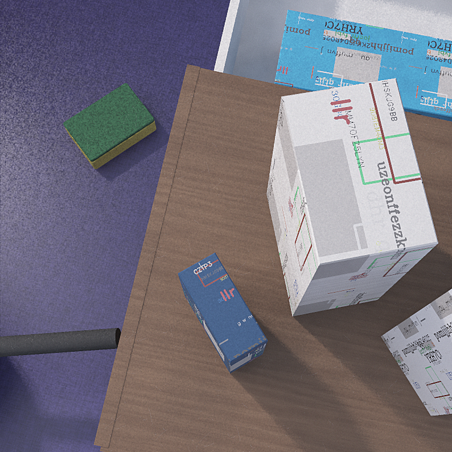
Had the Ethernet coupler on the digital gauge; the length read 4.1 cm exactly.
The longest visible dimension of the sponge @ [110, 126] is 9.8 cm.
